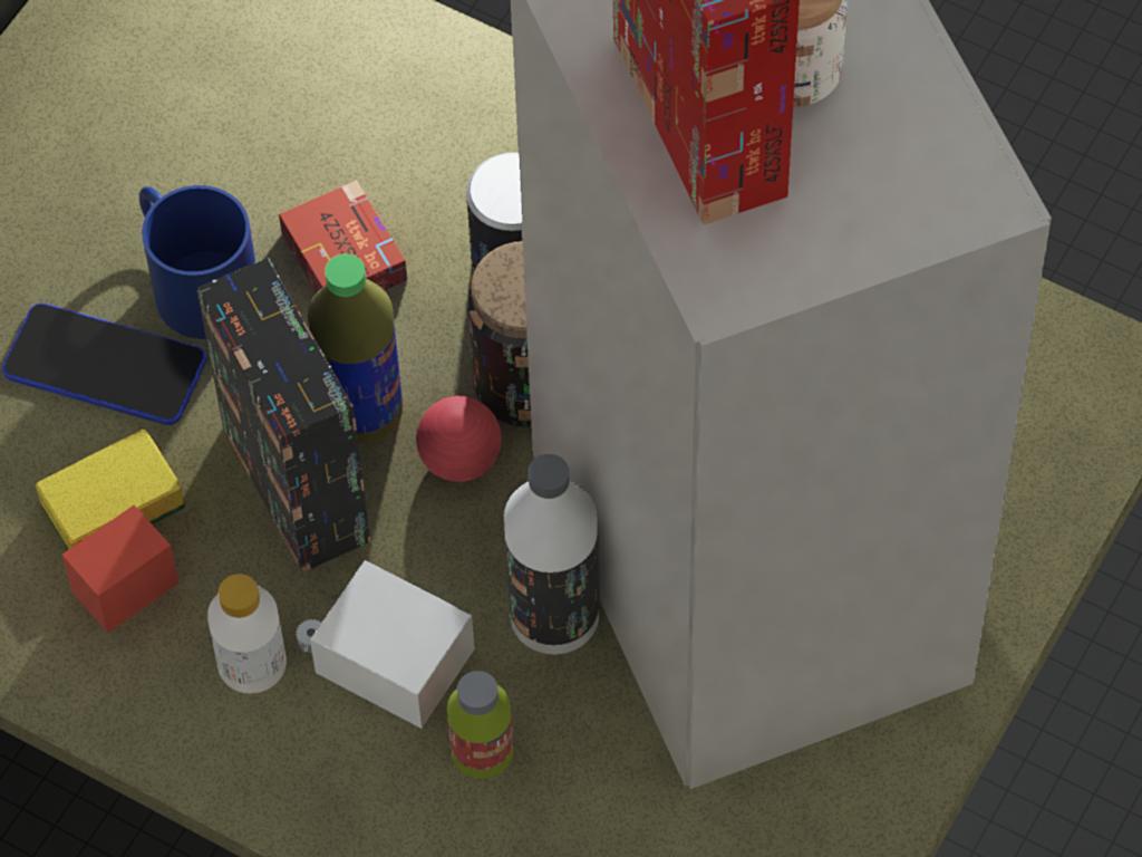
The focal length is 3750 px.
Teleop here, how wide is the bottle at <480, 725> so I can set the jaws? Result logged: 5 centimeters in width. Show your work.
Actual size ≈ 5.0 cm (from the question)
There's nothing to calculate: the width is 5.0 cm.
